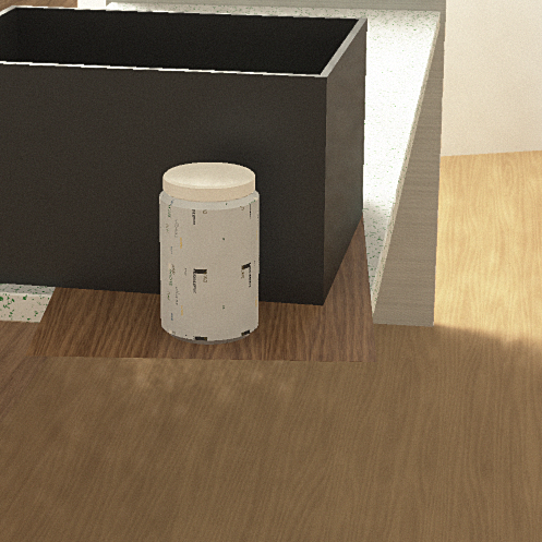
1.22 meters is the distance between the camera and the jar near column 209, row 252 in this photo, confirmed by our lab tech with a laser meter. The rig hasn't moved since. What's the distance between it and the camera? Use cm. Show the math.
Depth ~ 122.0 cm (as stated)
No estimate is needed, so the answer is 122.0 cm.
